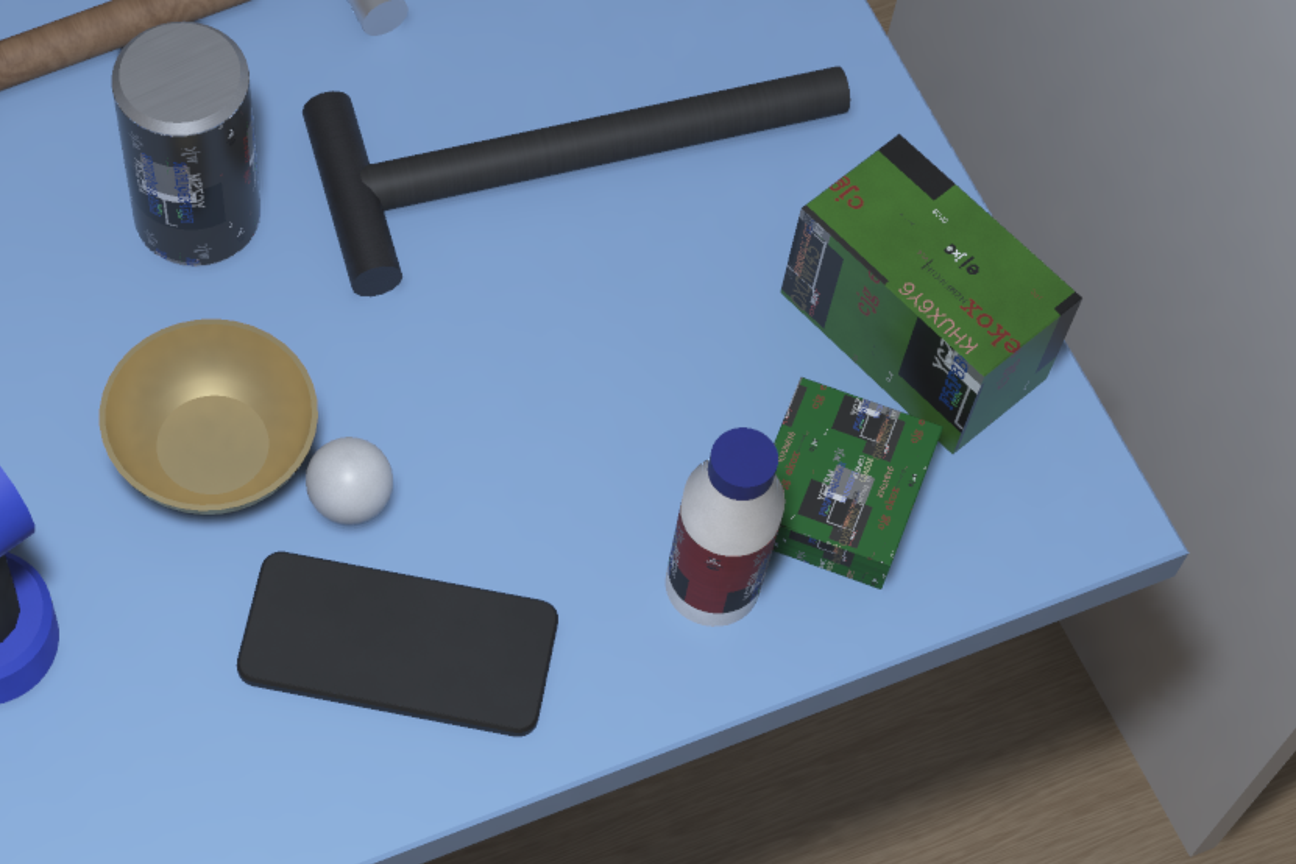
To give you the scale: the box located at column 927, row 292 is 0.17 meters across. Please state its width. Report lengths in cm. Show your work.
True size = 17.0 cm (your figure)
So the width is 17.0 cm.
